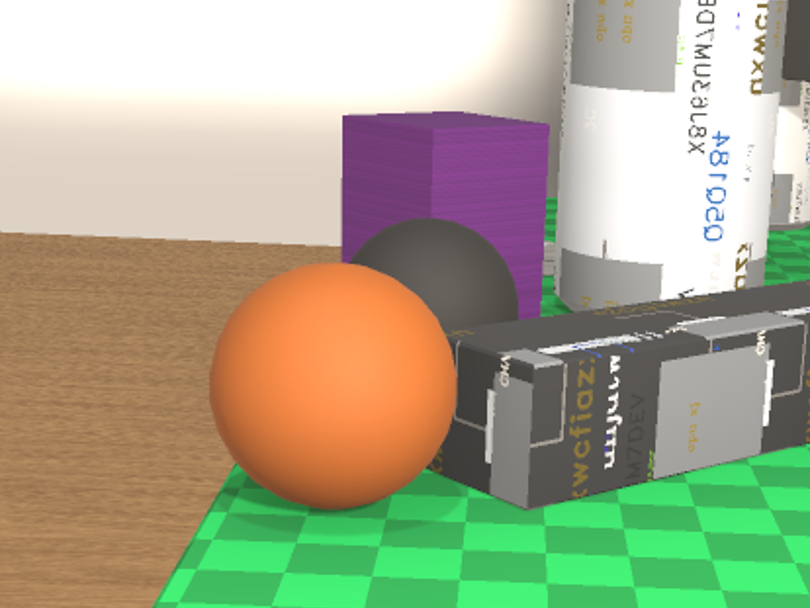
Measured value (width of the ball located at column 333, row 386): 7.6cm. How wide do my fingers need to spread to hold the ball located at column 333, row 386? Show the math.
True size = 7.6 cm (as stated)
No estimate is needed, so the answer is 7.6 cm.
